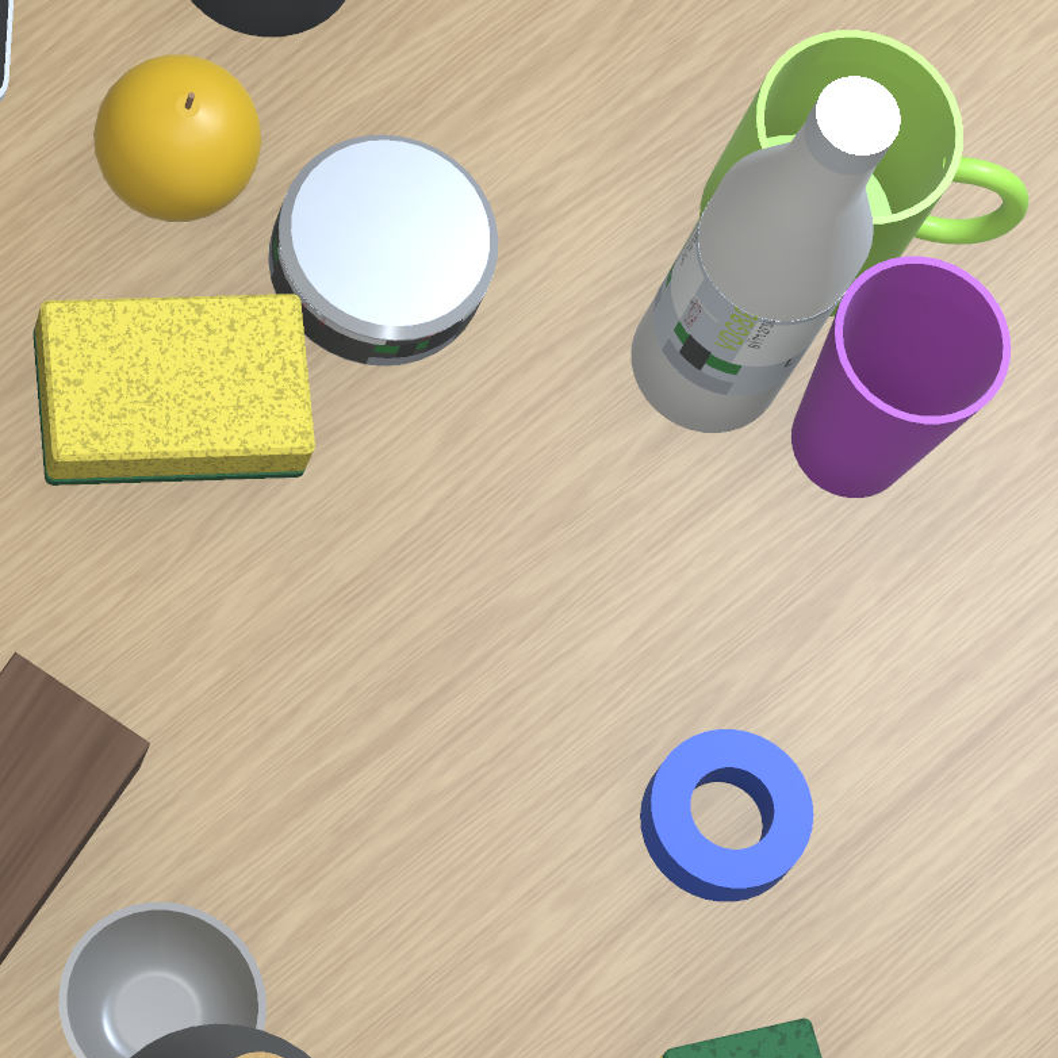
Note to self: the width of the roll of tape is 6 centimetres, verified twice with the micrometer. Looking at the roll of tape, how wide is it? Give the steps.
True size ≈ 6.0 cm, as given
Answer: 6.0 cm
